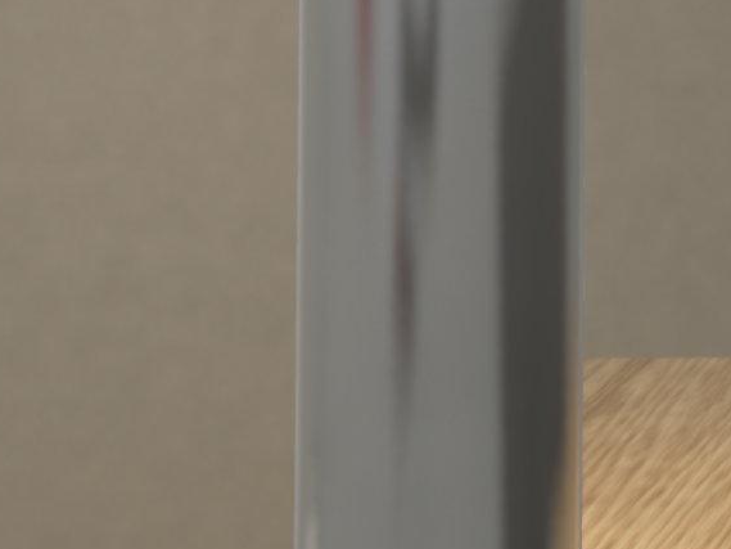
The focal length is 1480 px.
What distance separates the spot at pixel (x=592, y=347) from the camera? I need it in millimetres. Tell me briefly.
The spot at pixel (x=592, y=347) sits about 2646 mm away.
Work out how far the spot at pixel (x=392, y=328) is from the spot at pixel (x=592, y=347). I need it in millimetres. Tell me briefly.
Around 2346 mm, point to point.
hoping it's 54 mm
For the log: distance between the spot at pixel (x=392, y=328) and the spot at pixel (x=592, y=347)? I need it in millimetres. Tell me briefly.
About 2346 mm apart.
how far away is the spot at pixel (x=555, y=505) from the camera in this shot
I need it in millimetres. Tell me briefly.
It's roughly 345 mm from the lens.
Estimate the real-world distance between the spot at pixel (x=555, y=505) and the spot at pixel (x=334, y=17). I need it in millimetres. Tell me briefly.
Just about 124 mm.
